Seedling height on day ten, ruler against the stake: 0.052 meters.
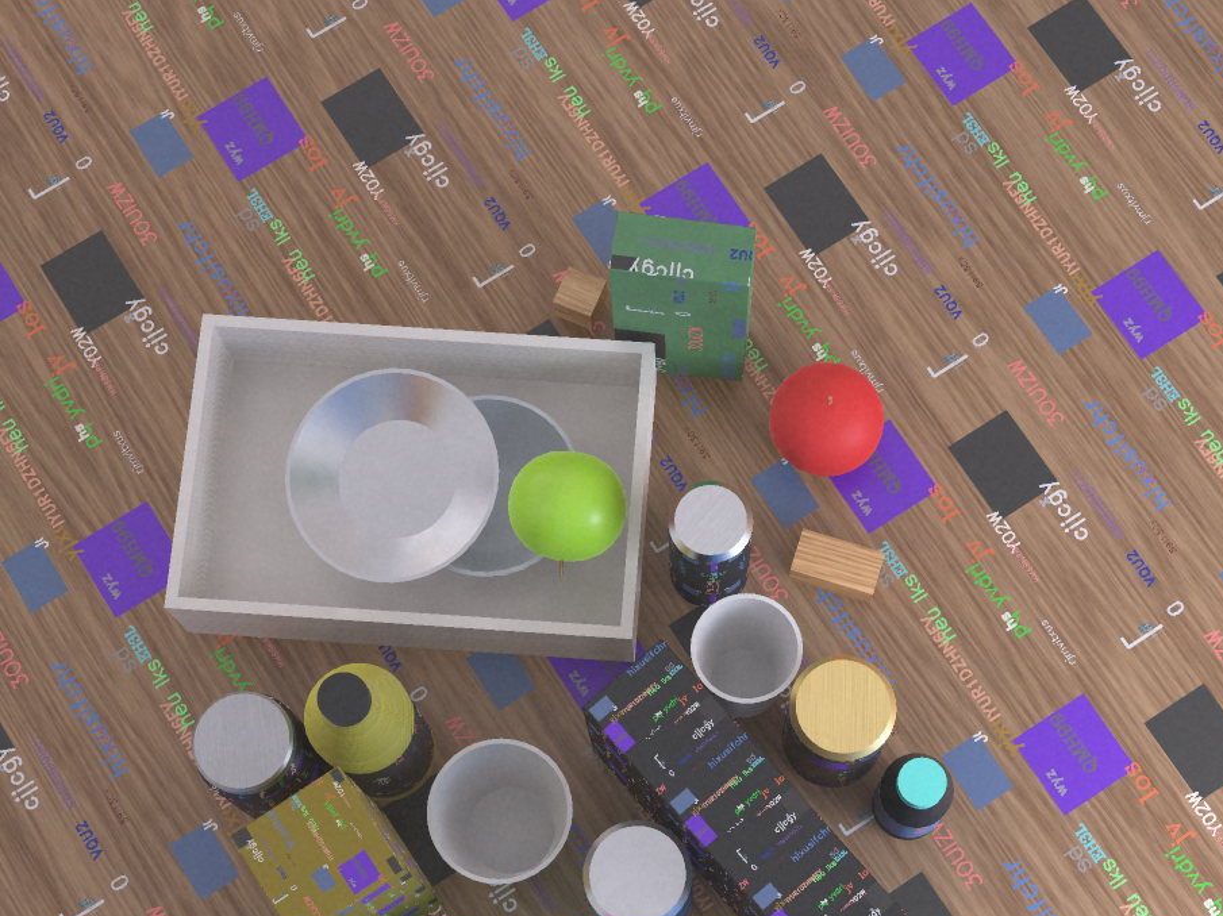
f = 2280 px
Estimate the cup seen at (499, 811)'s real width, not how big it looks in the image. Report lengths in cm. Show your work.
Distance ≈ 141.9 cm
Endpoints: (448, 862), (551, 759)
Apparent size = √((551 − 448)² + (862 − 759)²) = 146 px
True size = distance × apparent size / focal length = 141.9 × 146 / 2280 = 9.1 cm
